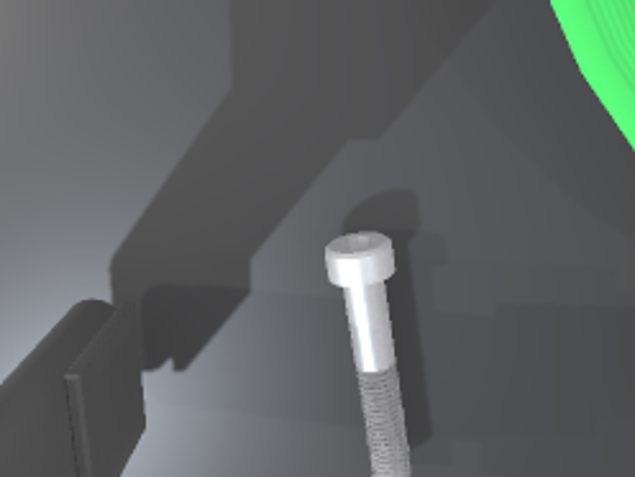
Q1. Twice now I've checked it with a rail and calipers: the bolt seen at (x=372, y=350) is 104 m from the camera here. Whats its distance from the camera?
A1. 104 m can't be right. It looks like about 104 mm.

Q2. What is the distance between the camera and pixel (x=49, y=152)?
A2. 107 mm

